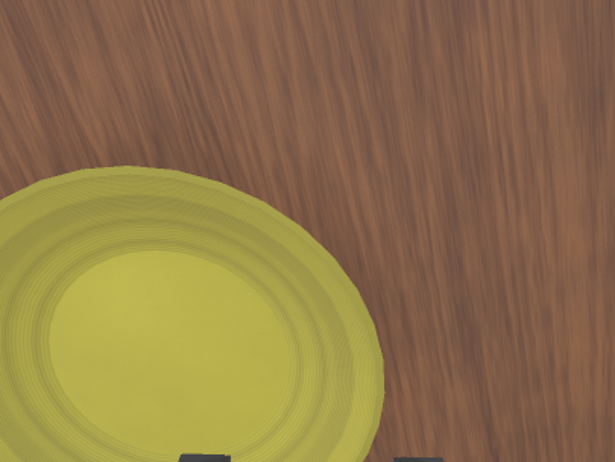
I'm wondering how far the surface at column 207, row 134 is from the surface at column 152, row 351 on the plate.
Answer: About 9.9 cm.
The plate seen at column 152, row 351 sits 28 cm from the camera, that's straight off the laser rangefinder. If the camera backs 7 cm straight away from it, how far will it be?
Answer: 35 cm.
